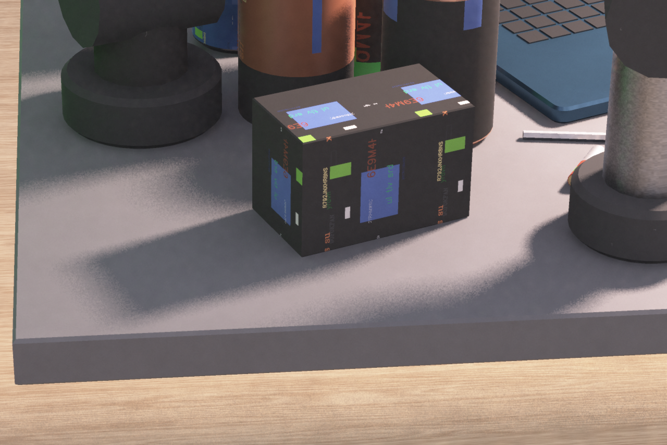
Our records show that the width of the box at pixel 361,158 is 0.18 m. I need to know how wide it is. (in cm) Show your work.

Real size = 18.0 cm (given)
So the width is 18.0 cm.
